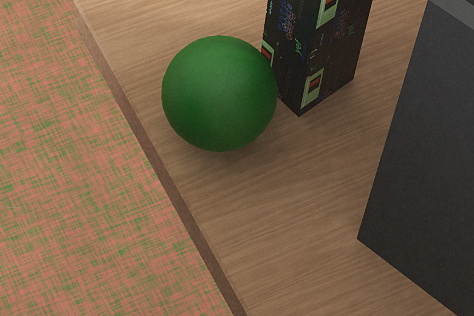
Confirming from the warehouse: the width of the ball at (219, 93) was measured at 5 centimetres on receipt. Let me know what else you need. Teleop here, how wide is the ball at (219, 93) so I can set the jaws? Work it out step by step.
Real size = 5.0 cm (as stated)
So the width is 5.0 cm.
